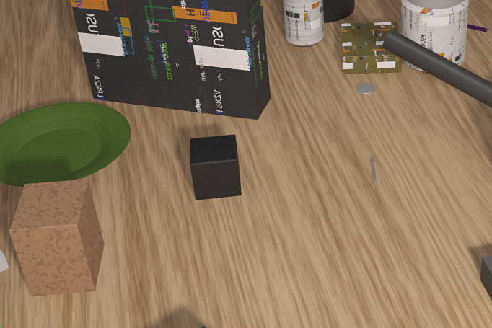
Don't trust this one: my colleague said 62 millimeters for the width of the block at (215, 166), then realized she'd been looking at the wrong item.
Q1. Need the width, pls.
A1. About 48 millimeters.

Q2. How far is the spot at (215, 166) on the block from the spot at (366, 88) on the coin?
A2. About 258 millimeters.

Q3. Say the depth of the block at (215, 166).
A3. About 880 millimeters.

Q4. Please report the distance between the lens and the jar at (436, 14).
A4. About 1042 millimeters.

